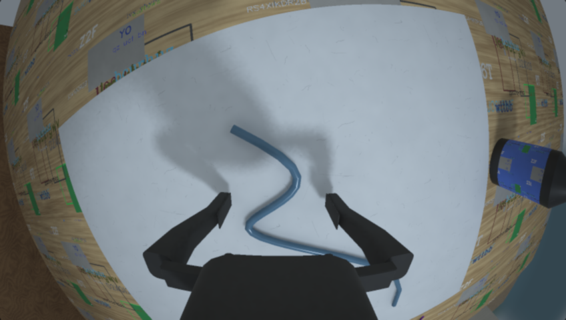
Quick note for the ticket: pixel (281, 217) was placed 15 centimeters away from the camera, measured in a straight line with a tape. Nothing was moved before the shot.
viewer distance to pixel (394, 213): 15 centimeters
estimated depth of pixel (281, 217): 15 centimeters
